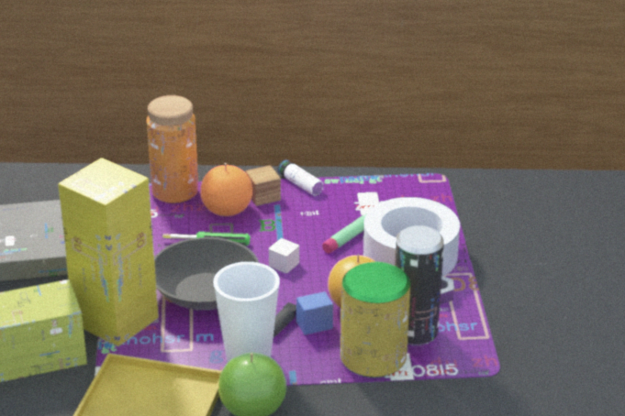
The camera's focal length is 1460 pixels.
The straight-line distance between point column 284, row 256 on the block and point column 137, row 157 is 0.55 meters.
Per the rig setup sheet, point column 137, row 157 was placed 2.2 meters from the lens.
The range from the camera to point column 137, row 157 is 2.2 meters.
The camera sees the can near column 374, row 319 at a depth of 1.53 meters.
